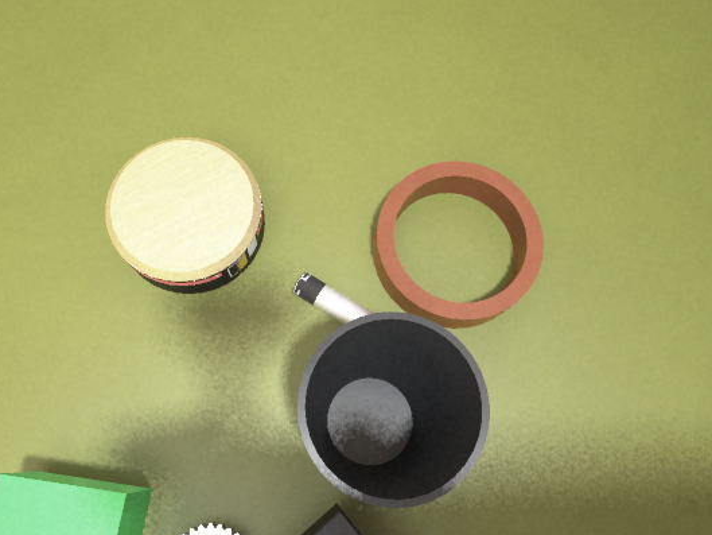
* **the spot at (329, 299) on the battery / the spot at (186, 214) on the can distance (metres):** 0.09
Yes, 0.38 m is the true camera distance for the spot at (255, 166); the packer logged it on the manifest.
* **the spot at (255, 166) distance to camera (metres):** 0.38
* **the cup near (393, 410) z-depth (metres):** 0.34
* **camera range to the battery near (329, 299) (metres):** 0.34
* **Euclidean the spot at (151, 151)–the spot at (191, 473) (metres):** 0.18
